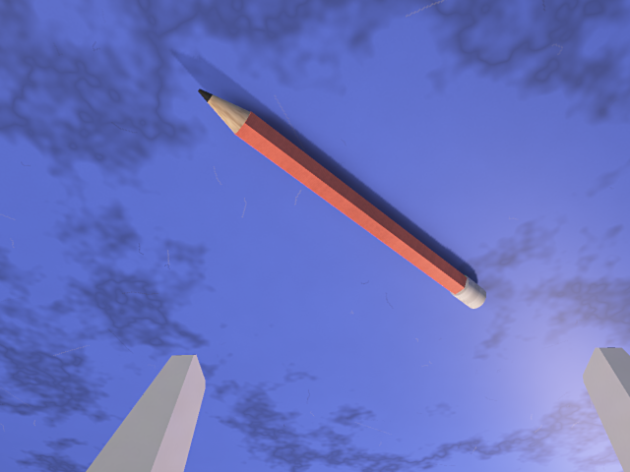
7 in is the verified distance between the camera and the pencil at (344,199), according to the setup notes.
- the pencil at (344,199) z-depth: 7 in
